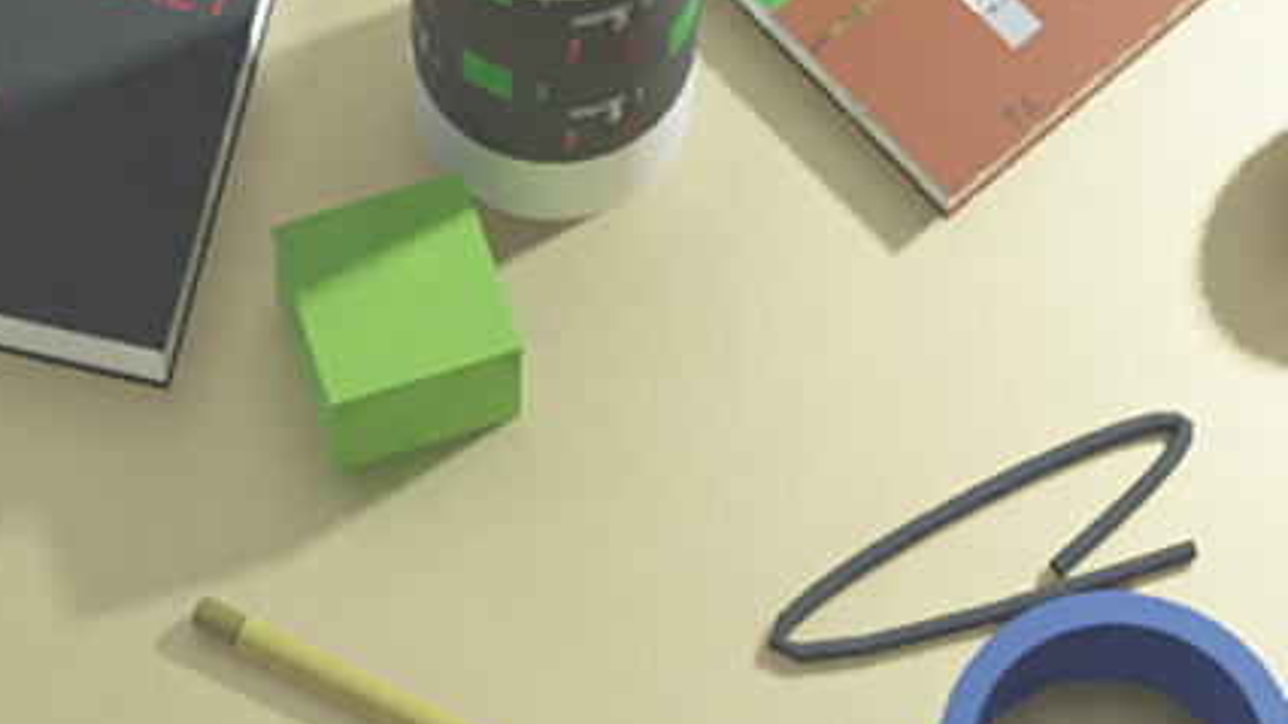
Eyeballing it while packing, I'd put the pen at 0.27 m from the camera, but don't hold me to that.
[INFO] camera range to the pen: 1.78 m
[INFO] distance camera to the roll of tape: 1.77 m
